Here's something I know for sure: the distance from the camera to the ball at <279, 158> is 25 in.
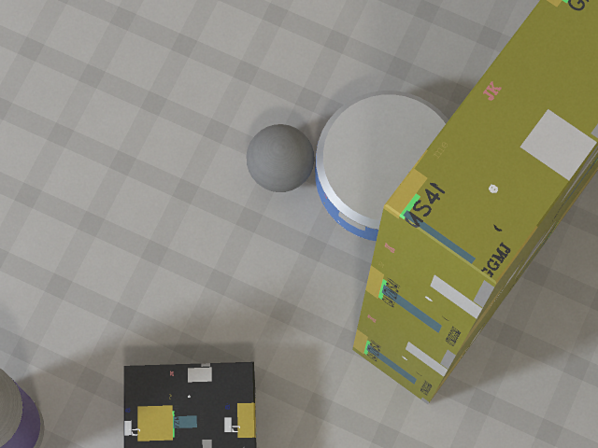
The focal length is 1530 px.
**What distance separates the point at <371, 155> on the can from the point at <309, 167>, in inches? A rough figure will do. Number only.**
1

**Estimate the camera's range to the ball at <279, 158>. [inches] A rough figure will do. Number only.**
25

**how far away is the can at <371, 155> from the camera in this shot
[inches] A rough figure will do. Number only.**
25

